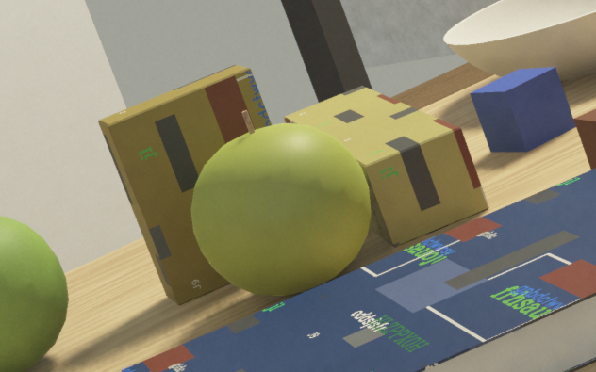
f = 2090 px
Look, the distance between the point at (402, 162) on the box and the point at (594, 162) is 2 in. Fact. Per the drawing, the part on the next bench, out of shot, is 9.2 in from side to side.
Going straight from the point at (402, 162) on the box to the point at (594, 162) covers 2 in.
